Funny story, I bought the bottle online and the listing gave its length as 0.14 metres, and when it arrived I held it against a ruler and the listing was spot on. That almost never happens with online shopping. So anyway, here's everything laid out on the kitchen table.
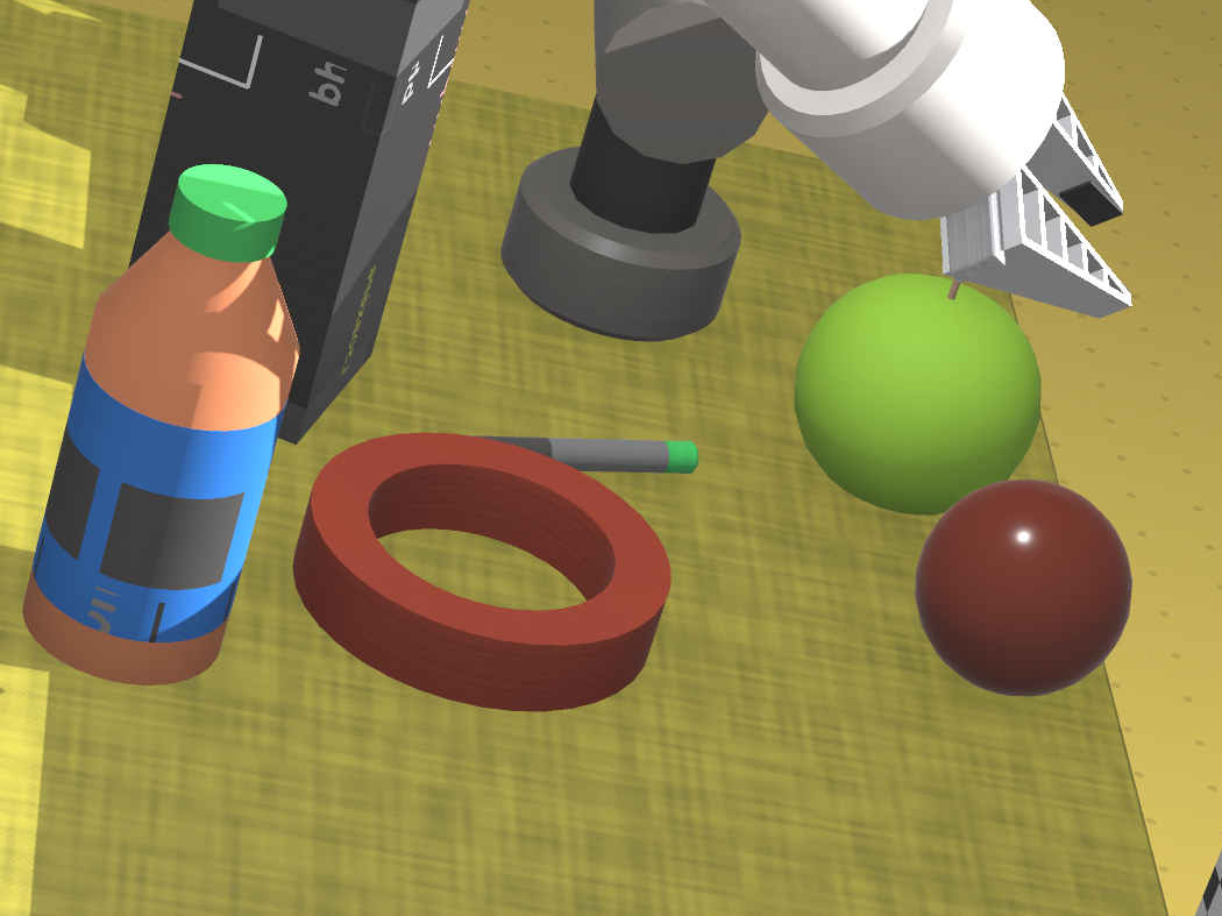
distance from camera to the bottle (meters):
1.18
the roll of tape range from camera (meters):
1.25
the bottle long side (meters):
0.14
